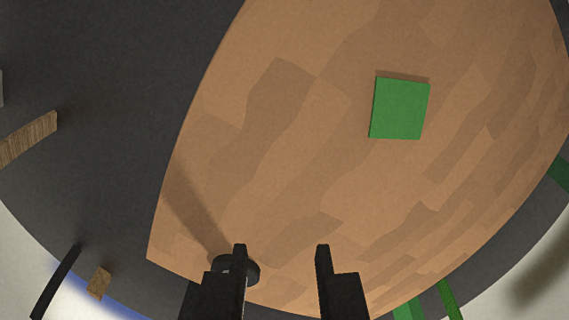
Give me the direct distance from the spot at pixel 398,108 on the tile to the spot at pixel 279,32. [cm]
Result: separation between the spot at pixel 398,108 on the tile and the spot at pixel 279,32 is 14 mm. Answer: That 14 mm doesn't fit this picture. I'd estimate 14.5 cm.
